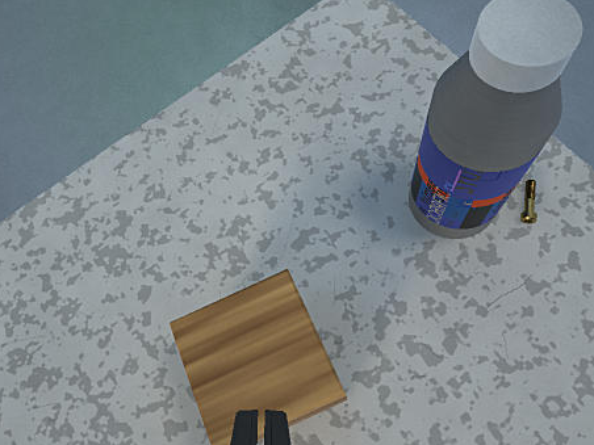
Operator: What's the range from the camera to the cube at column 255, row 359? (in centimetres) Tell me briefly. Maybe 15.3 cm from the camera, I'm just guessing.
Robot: Its depth is about 20.6 cm.
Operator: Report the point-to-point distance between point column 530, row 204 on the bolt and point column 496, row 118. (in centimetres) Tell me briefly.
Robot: Approximately 10.9 cm.
